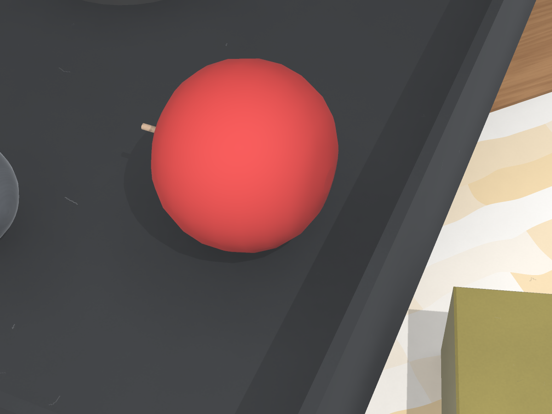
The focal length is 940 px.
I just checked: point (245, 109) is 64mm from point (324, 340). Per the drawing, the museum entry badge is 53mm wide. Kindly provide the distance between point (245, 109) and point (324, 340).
64mm.

